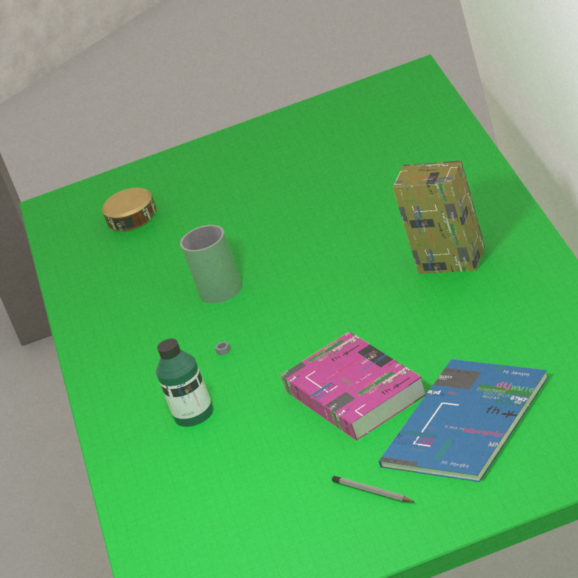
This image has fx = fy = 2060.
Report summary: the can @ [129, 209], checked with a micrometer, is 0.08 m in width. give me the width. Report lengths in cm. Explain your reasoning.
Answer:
True size ≈ 8.0 cm (your figure)
There's nothing to calculate: the width is 8.0 cm.
